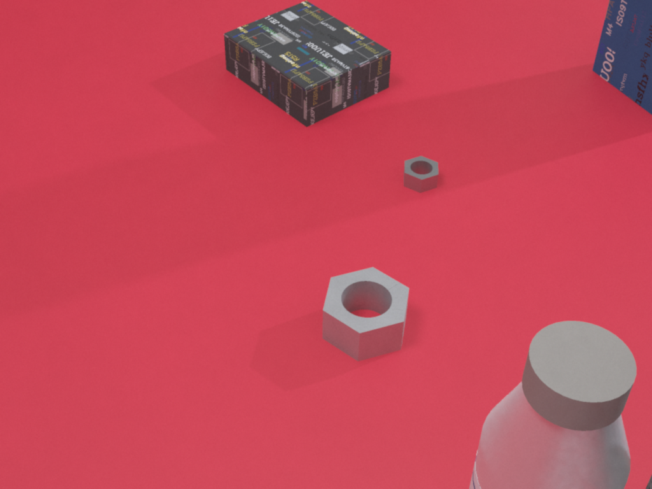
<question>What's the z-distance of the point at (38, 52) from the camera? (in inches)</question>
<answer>That's 25.3 inches.</answer>
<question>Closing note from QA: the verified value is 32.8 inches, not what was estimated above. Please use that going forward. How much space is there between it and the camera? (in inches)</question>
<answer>Depth: 32.8 inches.</answer>
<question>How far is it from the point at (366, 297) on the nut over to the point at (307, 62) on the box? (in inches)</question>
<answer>9.6 inches</answer>
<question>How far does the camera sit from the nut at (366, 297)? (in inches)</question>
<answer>23.7 inches.</answer>
